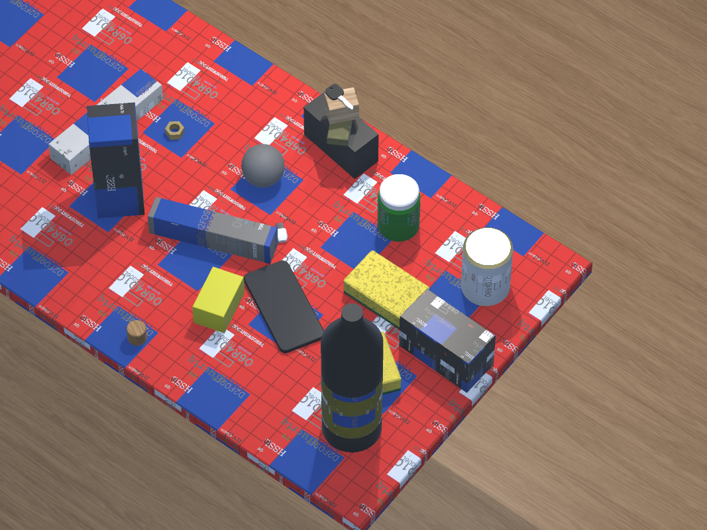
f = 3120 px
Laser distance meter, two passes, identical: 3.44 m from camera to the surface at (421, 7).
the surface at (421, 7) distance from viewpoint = 3.44 m.
